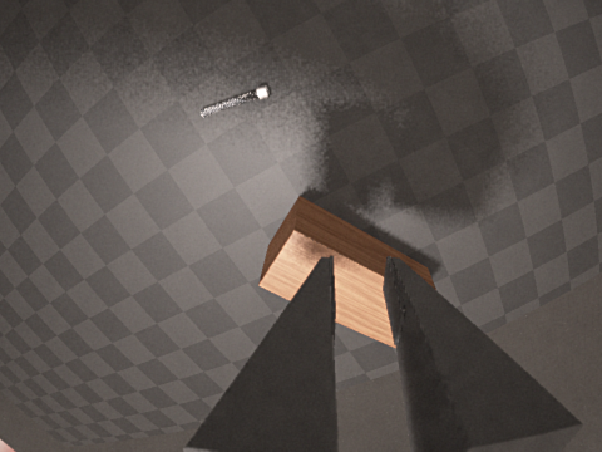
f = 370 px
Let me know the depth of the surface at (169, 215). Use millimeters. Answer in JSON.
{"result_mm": 235}
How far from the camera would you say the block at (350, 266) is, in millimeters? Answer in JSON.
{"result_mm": 192}
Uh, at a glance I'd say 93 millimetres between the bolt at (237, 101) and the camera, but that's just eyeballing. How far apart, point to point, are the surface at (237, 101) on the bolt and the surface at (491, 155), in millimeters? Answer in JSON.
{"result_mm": 153}
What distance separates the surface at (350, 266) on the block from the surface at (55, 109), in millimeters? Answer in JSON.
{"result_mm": 215}
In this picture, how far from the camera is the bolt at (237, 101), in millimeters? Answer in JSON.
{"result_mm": 193}
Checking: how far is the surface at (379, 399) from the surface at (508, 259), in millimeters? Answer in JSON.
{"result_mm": 1688}
